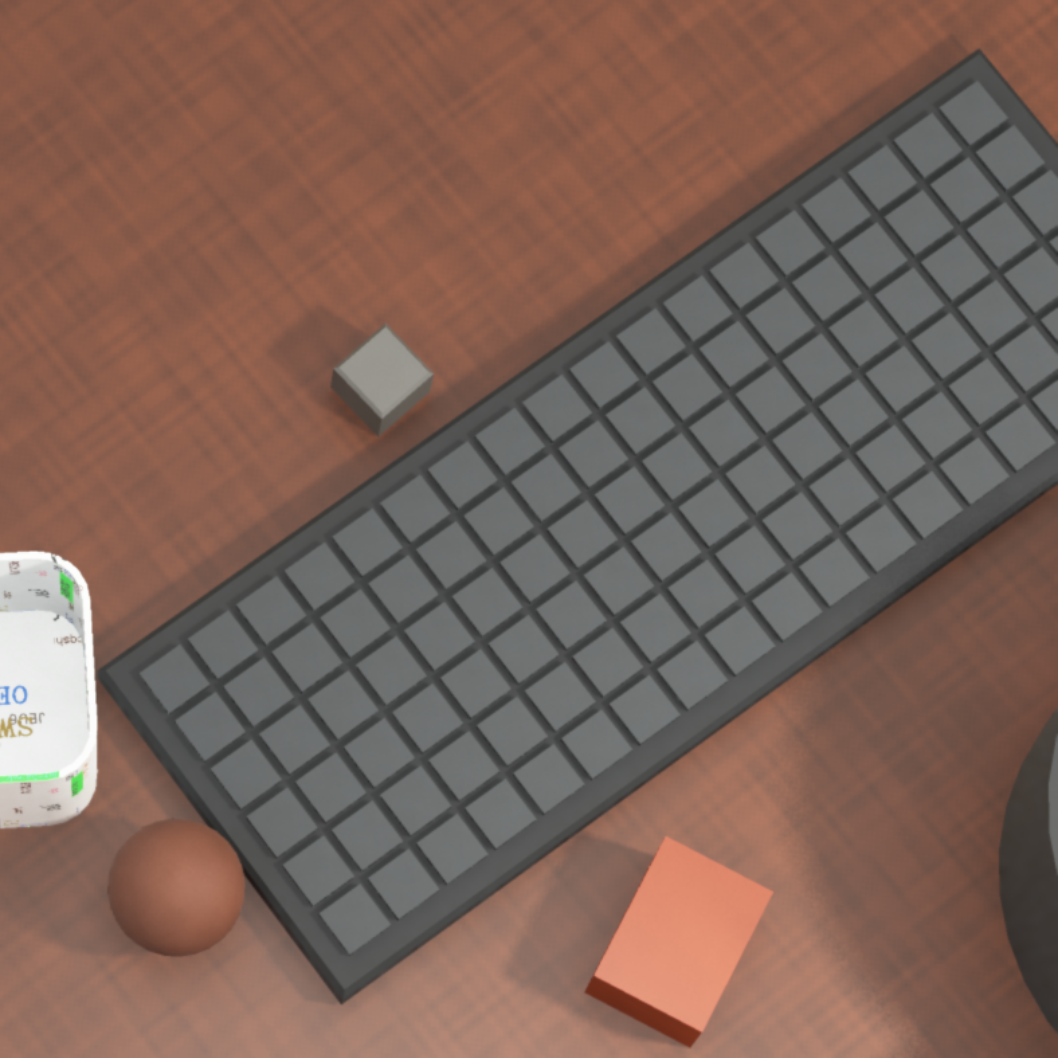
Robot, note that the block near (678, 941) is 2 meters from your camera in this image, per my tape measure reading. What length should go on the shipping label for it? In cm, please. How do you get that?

Distance ≈ 200.0 cm (given)
Endpoints: (639, 1020), (719, 863)
Apparent span = √((719 − 639)² + (1020 − 863)²) = 176 px
Focal length ≈ 4760 px
Physical span = distance × apparent span ÷ focal length = 200.0 × 176 ÷ 4760 = 7.4 cm
